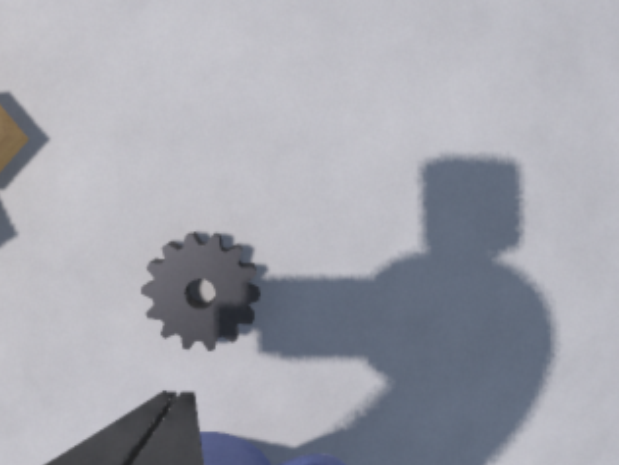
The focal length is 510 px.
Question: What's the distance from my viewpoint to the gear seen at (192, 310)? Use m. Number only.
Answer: 0.208

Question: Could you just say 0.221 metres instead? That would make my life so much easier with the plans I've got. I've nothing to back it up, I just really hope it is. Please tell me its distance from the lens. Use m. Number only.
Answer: 0.208

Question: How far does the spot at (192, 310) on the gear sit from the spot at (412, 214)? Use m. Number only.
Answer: 0.105

